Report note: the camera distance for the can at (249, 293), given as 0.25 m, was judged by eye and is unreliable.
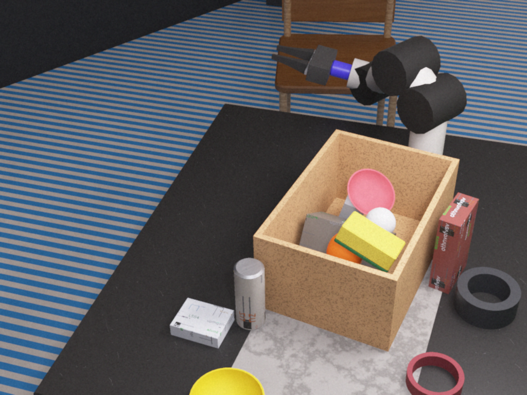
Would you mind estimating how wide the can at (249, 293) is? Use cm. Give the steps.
Distance from the camera ≈ 133.6 cm
Endpoints: (235, 294), (264, 293)
Apparent span = √((264 − 235)² + (294 − 293)²) = 29 px
Focal length ≈ 770 px
Real span = distance from the camera × apparent span ÷ focal length = 133.6 × 29 ÷ 770 = 5.0 cm
